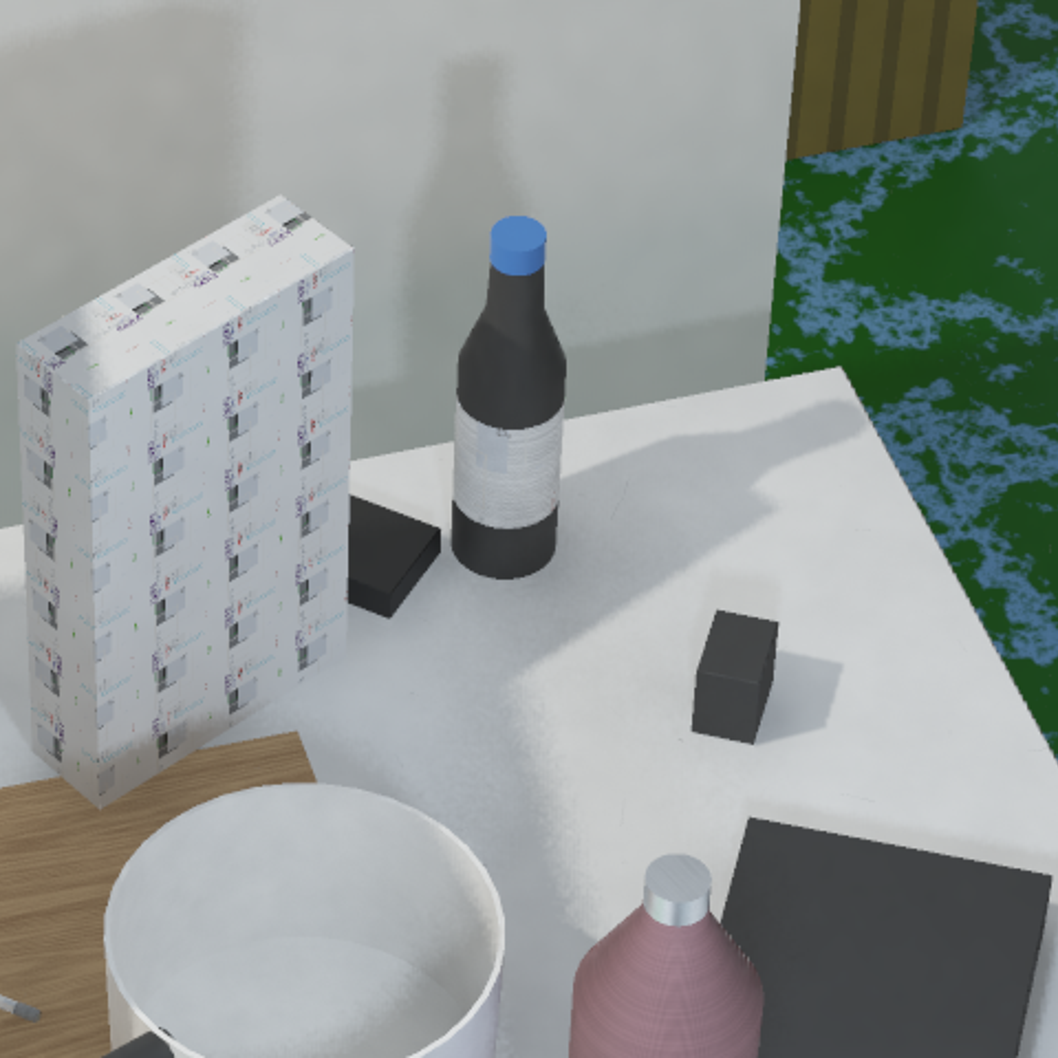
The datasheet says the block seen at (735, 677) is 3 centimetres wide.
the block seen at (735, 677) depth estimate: 206 centimetres
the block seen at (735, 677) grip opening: 3 centimetres
